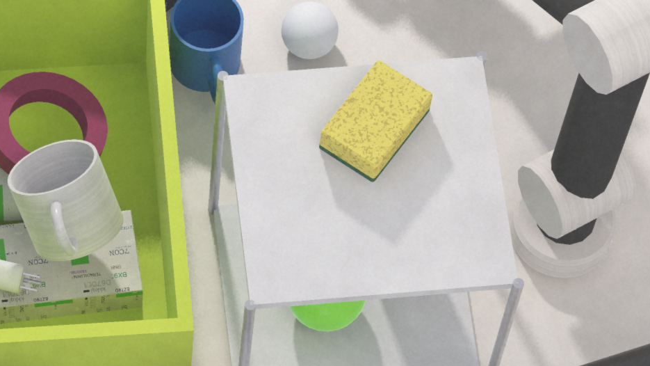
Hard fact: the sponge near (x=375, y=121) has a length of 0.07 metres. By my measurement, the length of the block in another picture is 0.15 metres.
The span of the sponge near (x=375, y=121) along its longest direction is 0.07 metres.
